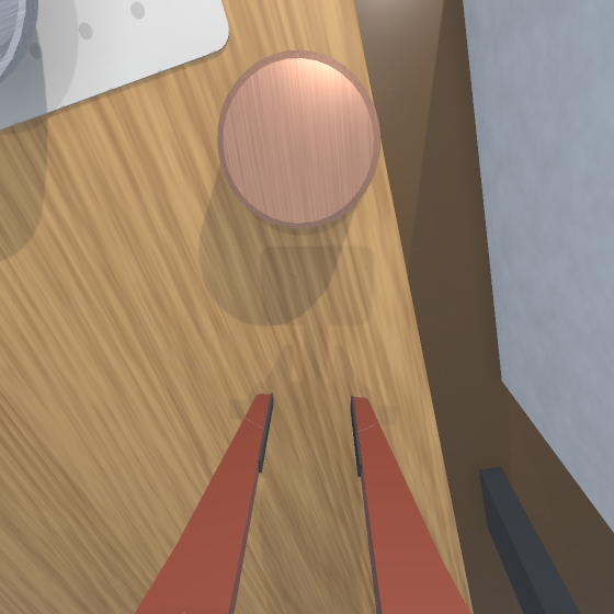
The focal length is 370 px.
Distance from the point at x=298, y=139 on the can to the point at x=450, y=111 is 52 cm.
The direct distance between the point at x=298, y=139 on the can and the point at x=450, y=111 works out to 52 cm.
